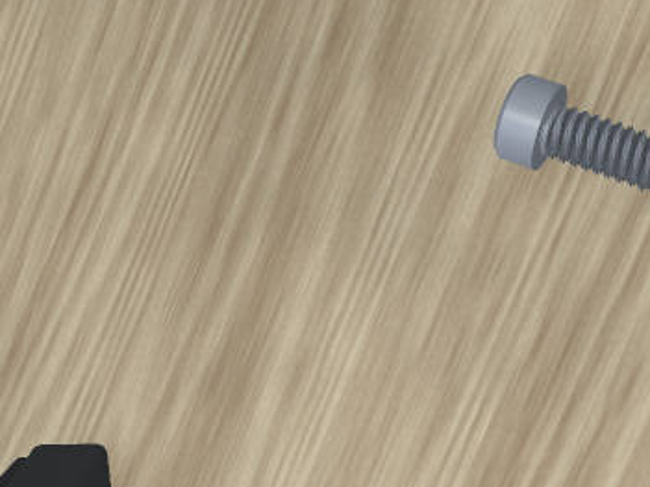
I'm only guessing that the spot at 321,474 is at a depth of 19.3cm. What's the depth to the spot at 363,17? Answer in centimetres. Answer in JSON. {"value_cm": 16.1}
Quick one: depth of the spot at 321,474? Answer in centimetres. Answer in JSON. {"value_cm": 16.6}
